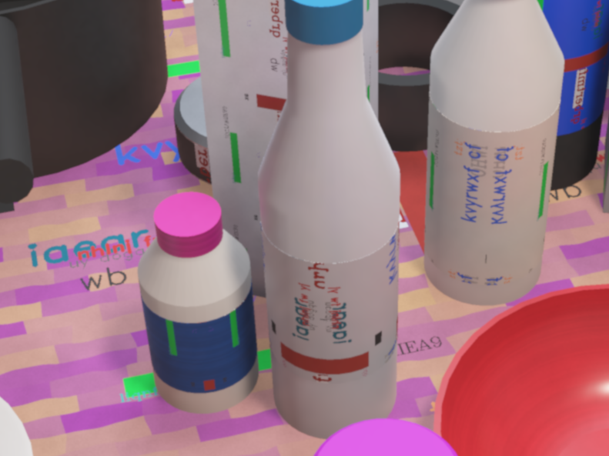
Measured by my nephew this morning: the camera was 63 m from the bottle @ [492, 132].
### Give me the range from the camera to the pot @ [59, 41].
74.2 centimeters

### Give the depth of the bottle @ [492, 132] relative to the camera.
It looks closer to 63 centimeters, so I'd double-check that 63 m.

